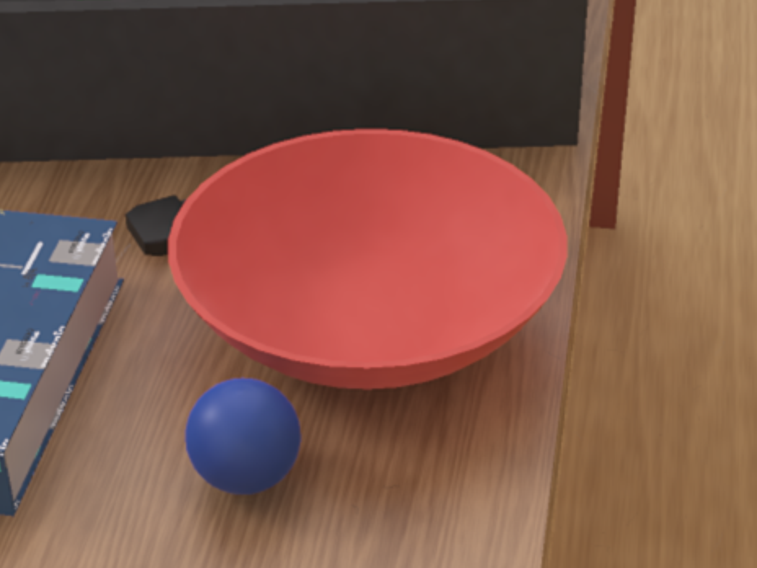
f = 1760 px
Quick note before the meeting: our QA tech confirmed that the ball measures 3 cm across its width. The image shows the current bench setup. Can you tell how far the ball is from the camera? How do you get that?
Actual size = 3.0 cm (as stated)
Endpoints: (186, 436), (299, 436)
Apparent size = 299 - 186 = 113 px
Distance from the camera = focal length * actual size / apparent size = 1760 * 3.0 / 113 = 46.7 cm
